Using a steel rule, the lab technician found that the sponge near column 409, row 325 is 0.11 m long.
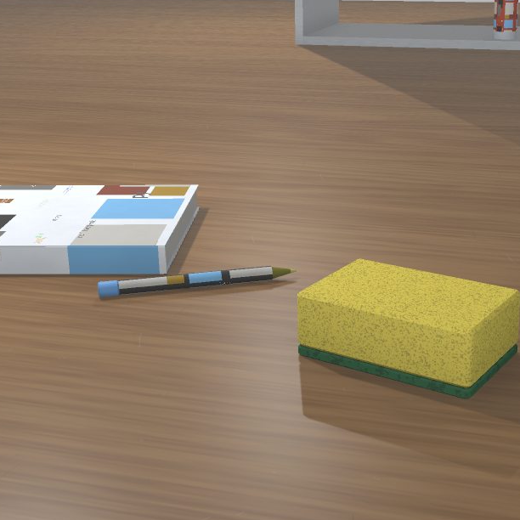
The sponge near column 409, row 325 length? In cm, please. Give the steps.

Physical span: about 11.0 cm (given)
There's nothing to calculate: the length is 11.0 cm.
